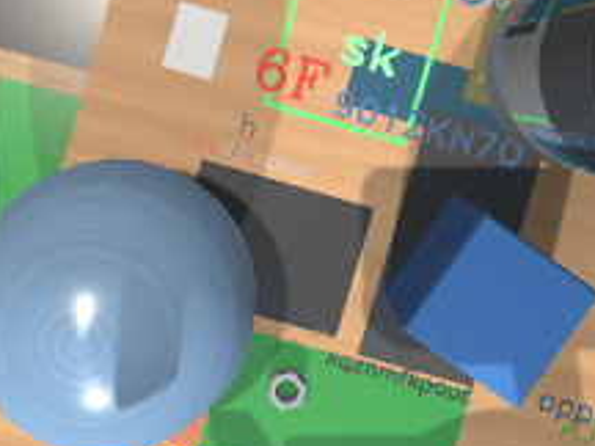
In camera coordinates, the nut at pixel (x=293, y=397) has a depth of 0.231 m.
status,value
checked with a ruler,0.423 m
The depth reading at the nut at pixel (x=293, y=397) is 0.423 m.
